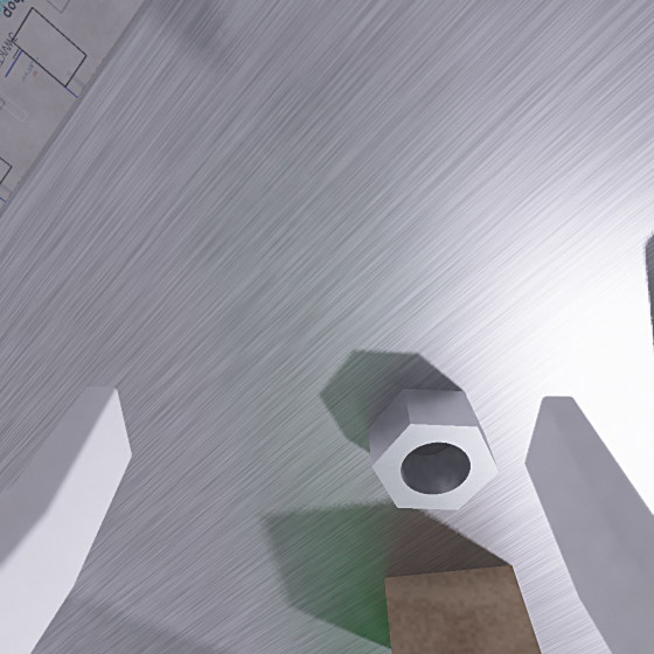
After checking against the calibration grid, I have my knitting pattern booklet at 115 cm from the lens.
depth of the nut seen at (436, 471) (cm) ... 21
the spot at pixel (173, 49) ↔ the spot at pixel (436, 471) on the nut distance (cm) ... 16
